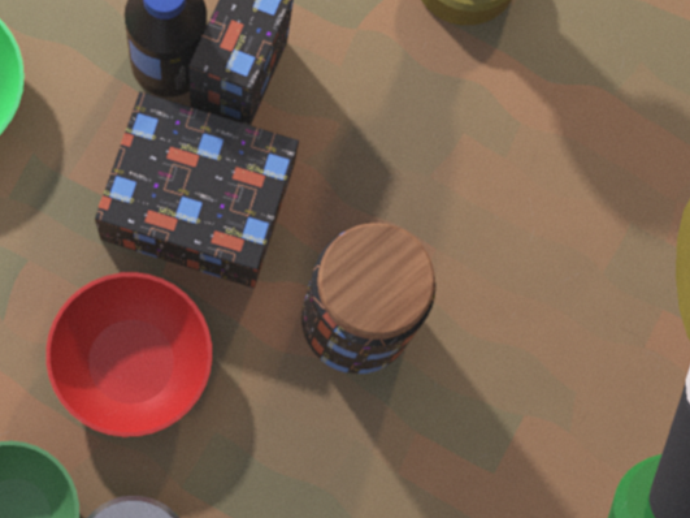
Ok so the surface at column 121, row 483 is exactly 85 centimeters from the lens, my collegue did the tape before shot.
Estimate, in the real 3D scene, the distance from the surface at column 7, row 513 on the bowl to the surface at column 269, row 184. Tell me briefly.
I get 24.9 centimeters.
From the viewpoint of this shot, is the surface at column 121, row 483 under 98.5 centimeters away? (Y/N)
Y
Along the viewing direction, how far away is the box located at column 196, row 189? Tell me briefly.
84.7 centimeters from the camera.
